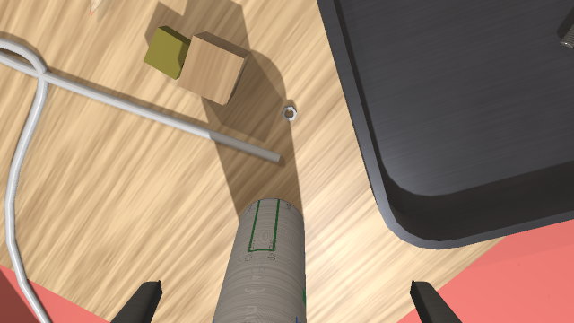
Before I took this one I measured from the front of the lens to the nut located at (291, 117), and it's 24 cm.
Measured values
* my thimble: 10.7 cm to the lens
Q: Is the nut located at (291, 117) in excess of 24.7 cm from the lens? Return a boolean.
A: false
